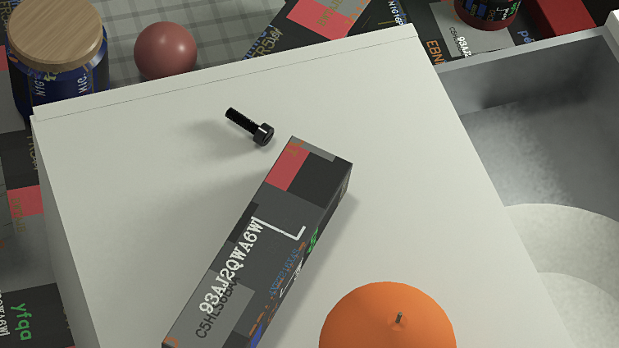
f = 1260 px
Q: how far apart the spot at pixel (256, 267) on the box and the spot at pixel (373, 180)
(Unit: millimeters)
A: ~127 mm
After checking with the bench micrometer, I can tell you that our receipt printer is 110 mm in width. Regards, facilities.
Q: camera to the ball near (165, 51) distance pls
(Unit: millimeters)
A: Its depth is about 1104 mm.
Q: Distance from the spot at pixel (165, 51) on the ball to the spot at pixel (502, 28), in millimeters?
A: Estimated: 339 mm.
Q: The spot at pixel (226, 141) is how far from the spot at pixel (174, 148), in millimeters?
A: It's about 36 mm.
